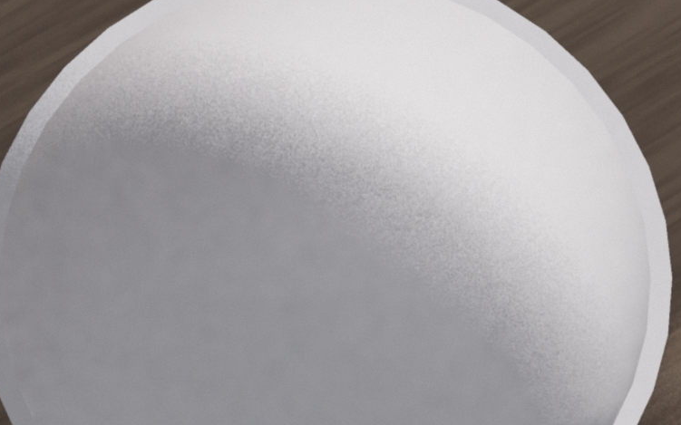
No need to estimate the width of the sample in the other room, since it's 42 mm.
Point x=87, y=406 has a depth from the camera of 666 mm.
